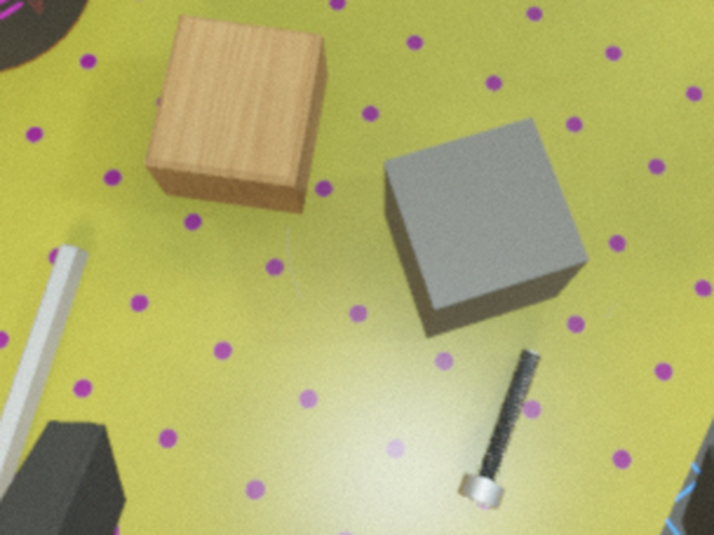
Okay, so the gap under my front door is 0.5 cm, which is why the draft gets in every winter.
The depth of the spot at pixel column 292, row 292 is 19 cm.
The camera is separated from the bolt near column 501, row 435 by 17.3 cm.
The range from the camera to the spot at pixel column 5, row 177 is 20 cm.
